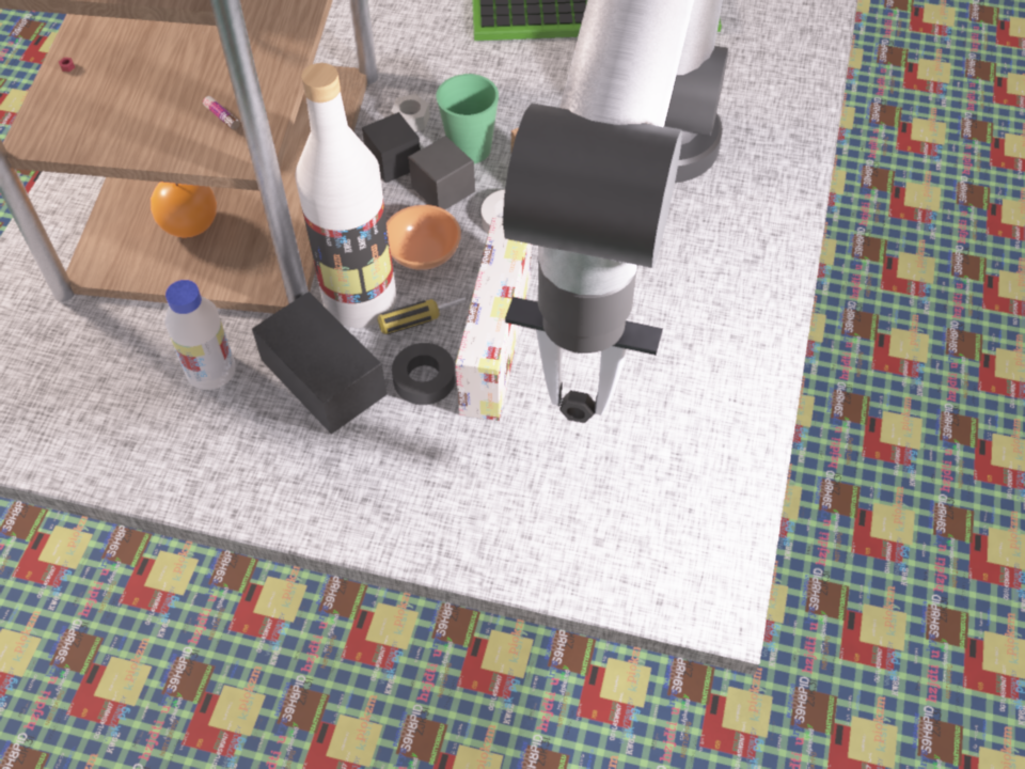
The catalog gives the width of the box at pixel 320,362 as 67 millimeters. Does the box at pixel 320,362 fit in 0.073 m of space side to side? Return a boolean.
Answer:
true
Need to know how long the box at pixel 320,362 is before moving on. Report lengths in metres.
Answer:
roughly 0.109 m
